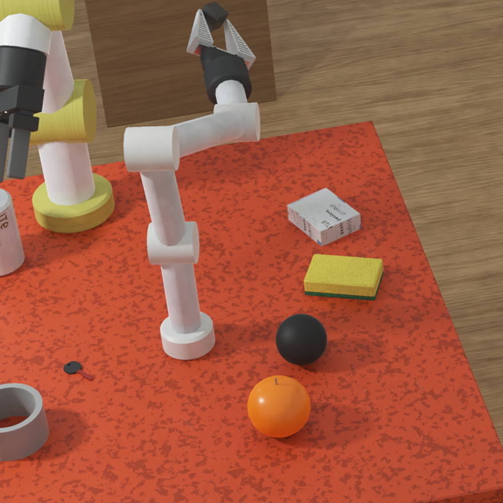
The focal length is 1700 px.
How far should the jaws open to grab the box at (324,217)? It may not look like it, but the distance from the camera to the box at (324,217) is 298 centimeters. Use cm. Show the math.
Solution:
Distance from the camera ≈ 298.0 cm (given)
Opposite edges: (299, 228), (349, 205)
Apparent span = sqrt((349 - 299)^2 + (228 - 205)^2) = 55 px
Physical span = distance from the camera * apparent span / focal length = 298.0 * 55 / 1700 = 9.6 cm
